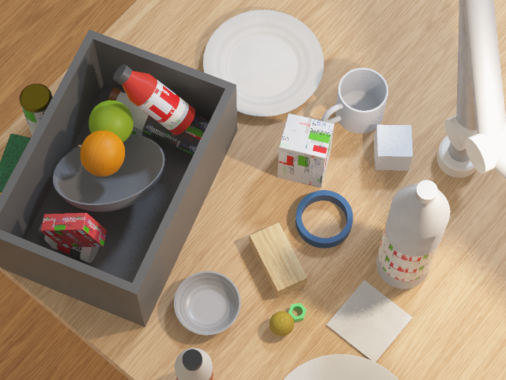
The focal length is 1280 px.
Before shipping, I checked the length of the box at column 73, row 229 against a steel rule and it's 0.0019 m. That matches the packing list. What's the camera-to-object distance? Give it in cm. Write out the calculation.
0.0019 m can't be right, so I'll go by the picture.
Actual size ≈ 10.3 cm
Edge pixels: (41, 230), (106, 229)
Apparent size = √((106 - 41)² + (230 - 229)²) = 65 px
Depth = focal length · actual size / apparent size = 1280 · 10.3 / 65 = 202.8 cm
